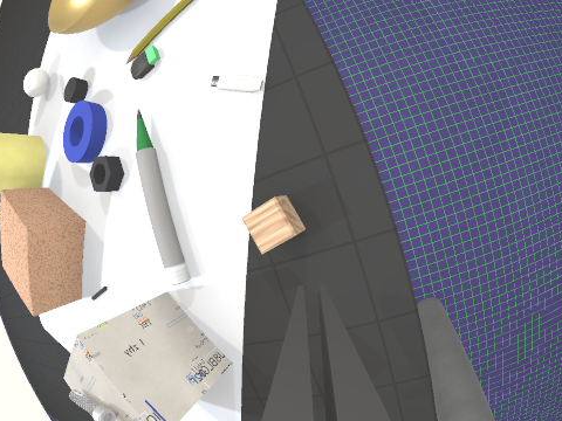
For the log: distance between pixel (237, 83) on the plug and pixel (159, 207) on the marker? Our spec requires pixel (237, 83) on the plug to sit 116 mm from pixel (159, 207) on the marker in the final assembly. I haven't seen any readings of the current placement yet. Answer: 106 mm.
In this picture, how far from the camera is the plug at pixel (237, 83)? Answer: 180 mm.
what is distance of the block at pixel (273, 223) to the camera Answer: 159 mm.
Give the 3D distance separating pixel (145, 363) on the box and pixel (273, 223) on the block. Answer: 128 mm.
